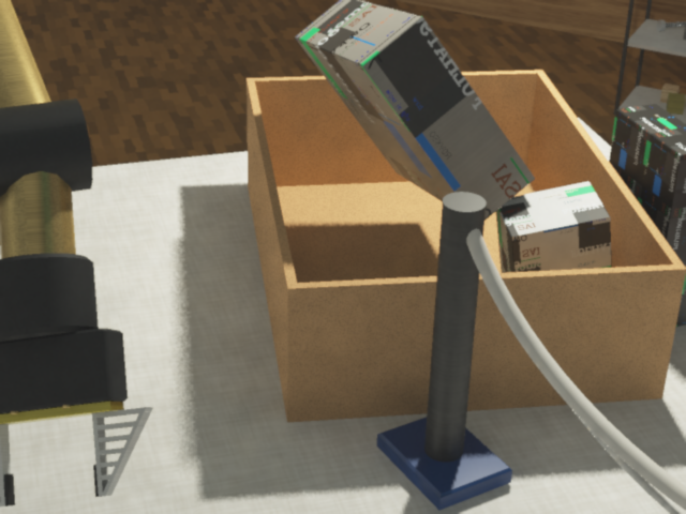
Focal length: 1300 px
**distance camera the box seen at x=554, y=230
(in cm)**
roughly 101.5 cm

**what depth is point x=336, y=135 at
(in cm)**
roughly 131.3 cm

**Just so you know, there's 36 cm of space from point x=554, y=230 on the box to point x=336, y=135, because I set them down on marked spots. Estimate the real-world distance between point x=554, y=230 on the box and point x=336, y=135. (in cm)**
36 cm

